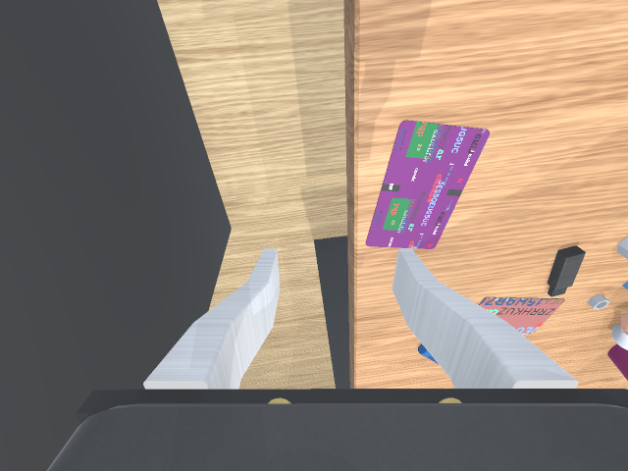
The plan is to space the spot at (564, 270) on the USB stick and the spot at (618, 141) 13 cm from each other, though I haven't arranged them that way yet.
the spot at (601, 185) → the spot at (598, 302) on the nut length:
13.7 cm
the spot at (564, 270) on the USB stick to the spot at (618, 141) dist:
10 cm
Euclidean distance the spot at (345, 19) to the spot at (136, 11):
75.1 cm
